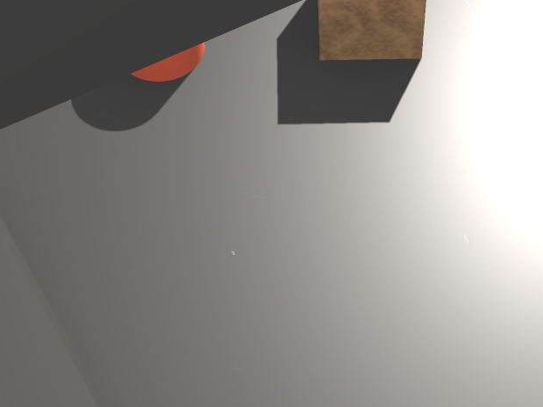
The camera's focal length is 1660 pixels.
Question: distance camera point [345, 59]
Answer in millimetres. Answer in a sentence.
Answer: The camera sees point [345, 59] at a depth of 498 mm.

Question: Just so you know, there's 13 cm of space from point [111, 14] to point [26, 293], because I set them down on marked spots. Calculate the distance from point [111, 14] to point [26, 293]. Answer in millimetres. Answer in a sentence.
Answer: Point [111, 14] and point [26, 293] are 130 mm apart.

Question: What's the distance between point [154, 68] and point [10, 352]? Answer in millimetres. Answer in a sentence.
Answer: A straight line from point [154, 68] to point [10, 352] would be 99 mm long.

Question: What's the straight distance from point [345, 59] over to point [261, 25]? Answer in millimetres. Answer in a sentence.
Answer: A string stretched from point [345, 59] to point [261, 25] would measure 28 mm.

